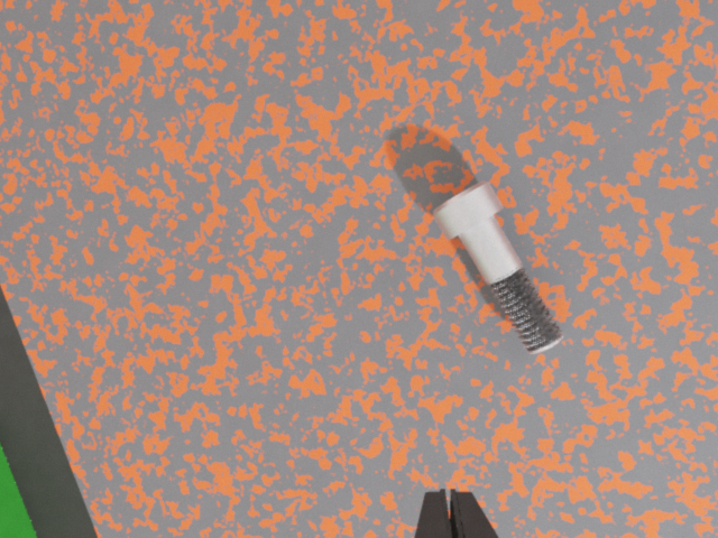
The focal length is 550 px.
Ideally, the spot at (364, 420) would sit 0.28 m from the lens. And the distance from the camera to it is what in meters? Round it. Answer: Roughly 0.25 m.
